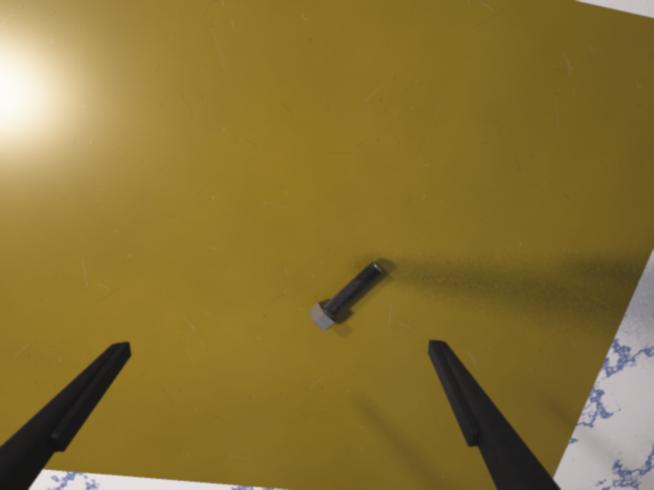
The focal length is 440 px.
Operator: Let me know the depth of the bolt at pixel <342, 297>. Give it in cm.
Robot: 21.1 cm
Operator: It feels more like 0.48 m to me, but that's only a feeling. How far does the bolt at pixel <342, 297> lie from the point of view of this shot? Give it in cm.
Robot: 21.1 cm
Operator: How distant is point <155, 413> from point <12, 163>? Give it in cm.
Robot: 14.2 cm
